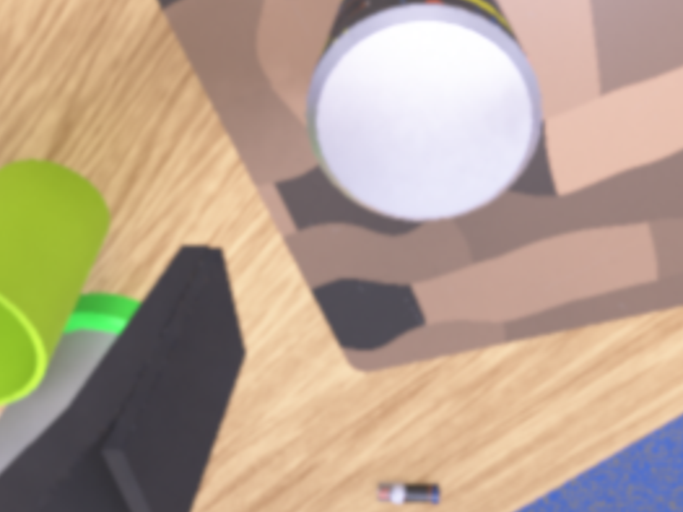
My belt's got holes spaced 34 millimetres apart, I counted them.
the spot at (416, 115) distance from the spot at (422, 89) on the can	9 millimetres.
